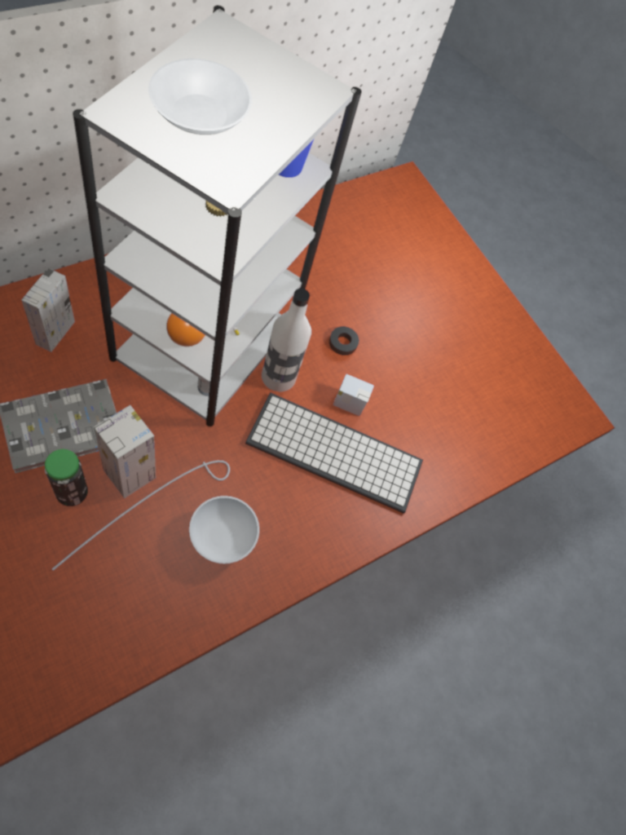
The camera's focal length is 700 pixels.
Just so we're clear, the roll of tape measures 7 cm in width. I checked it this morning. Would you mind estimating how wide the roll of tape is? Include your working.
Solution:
True span = 7.0 cm (as stated)
No estimate is needed, so the answer is 7.0 cm.
